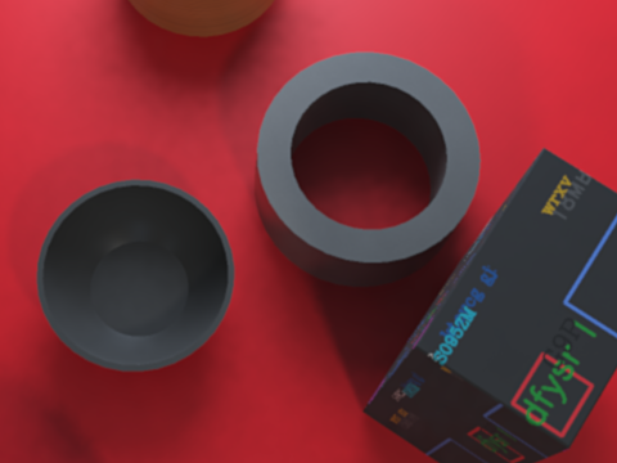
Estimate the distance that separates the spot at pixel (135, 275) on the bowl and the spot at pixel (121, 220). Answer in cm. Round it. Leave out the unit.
3
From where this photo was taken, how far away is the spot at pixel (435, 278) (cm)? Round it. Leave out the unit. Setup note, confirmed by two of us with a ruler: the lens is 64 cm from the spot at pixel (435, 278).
64
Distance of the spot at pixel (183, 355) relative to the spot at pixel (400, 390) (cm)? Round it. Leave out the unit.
11
